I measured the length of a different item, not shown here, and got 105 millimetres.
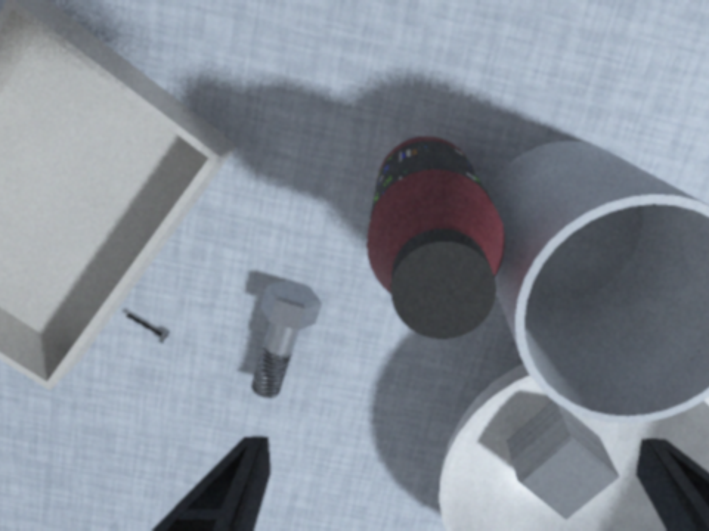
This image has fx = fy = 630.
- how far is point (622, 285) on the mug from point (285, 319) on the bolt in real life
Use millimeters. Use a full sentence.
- The segment joining point (285, 319) on the bolt and point (622, 285) on the mug has a length of 166 millimetres.
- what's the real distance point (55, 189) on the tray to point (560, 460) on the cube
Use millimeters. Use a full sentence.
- Point (55, 189) on the tray and point (560, 460) on the cube are 282 millimetres apart.
